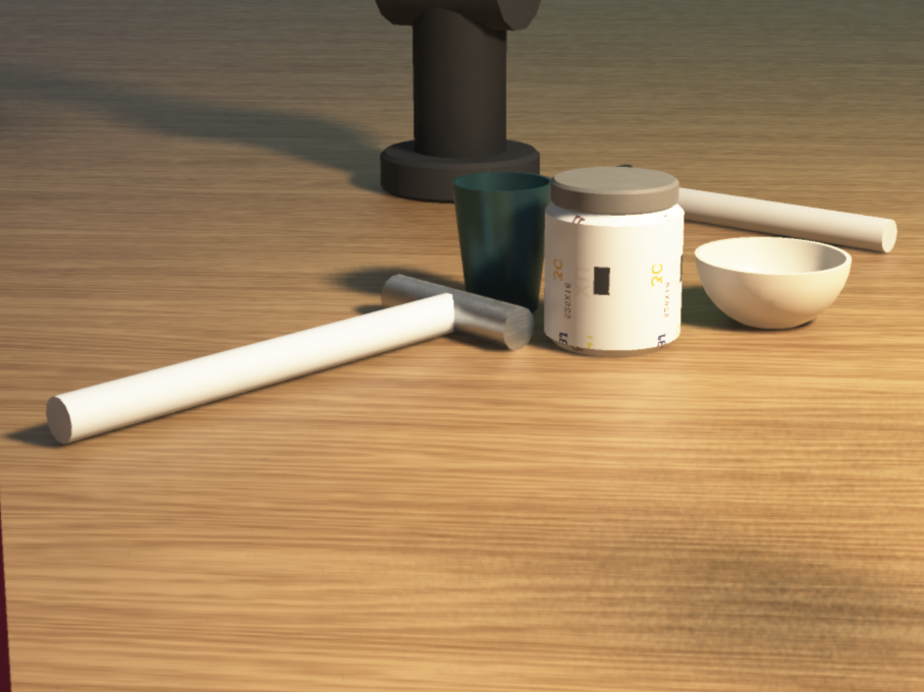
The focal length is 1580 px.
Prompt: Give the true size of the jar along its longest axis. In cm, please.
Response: 11.6 centimetres

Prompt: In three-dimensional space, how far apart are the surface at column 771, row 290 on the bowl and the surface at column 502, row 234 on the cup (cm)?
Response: 17.2 centimetres

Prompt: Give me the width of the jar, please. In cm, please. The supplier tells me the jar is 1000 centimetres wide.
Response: About 8.2 centimetres, going by the photo. Is 1000 centimetres a typo?

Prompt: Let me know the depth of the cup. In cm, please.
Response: 99.9 centimetres

